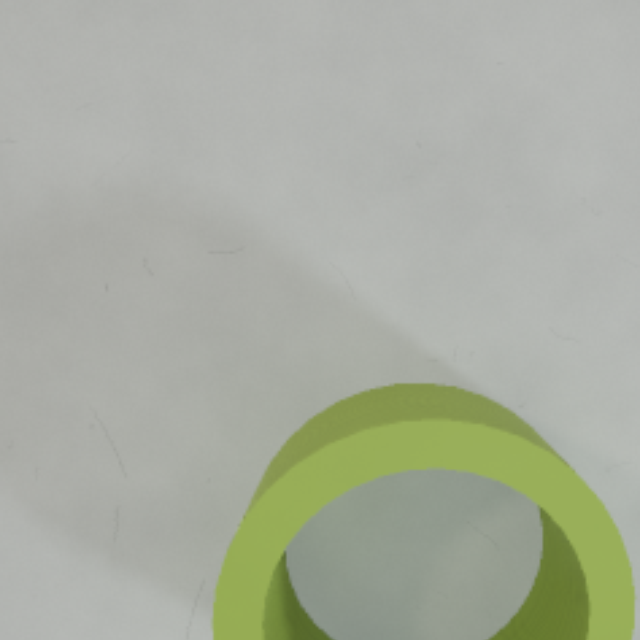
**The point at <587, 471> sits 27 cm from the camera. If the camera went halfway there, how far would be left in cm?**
13.5 cm

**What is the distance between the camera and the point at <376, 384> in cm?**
27.3 cm

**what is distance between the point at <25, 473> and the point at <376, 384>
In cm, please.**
13.1 cm

